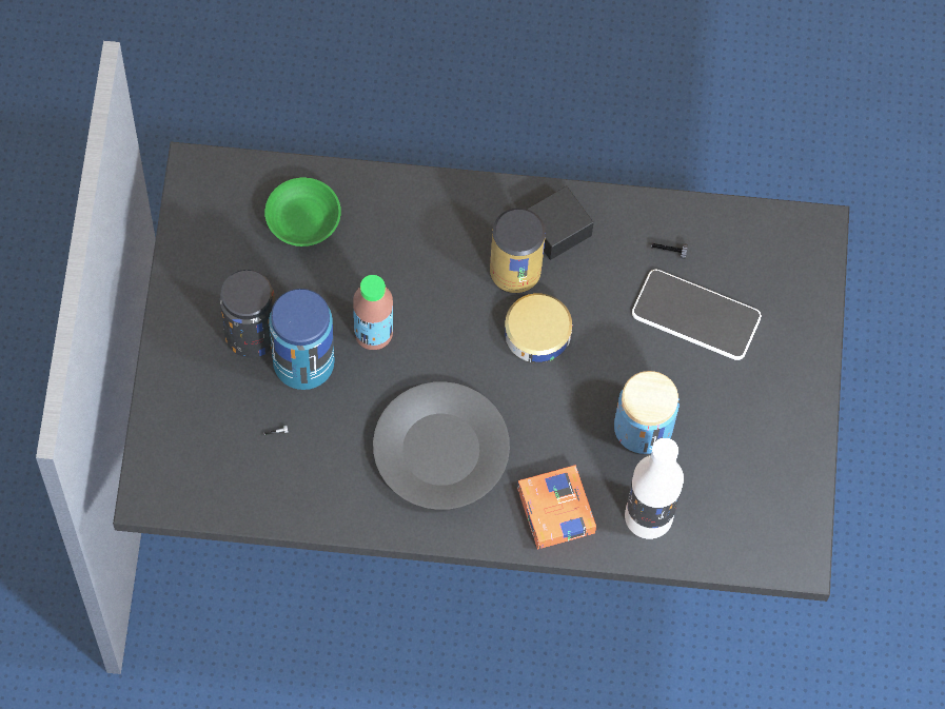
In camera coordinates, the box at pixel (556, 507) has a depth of 350 cm.
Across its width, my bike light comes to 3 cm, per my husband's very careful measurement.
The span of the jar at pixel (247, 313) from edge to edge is 6 cm.
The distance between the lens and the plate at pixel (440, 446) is 356 cm.
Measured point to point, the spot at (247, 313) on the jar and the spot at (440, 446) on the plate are 30 cm apart.
